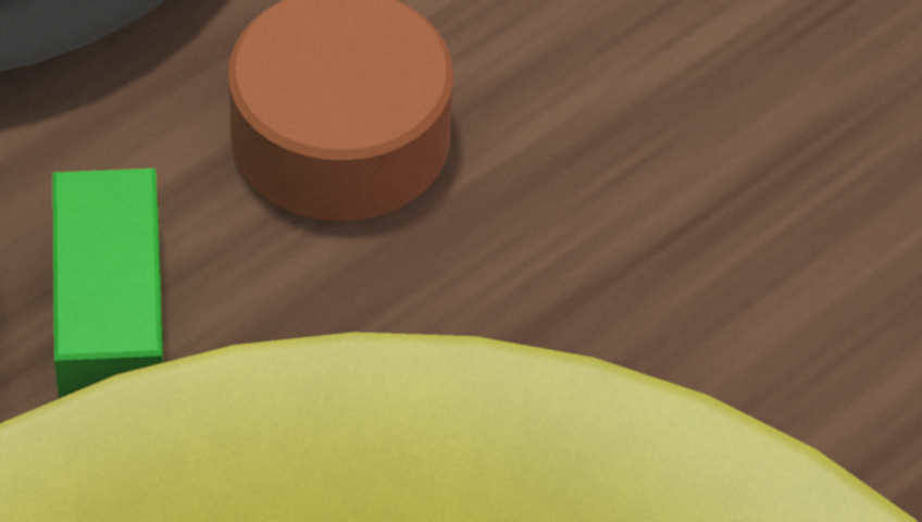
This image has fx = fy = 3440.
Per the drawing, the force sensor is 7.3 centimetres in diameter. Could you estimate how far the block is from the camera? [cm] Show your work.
Real span ≈ 2.0 cm
Endpoints: (53, 285), (159, 281)
Apparent span = √((159 - 53)² + (285 - 281)²) = 106 px
Distance = focal length · real span / apparent span = 3440 · 2.0 / 106 = 64.9 cm
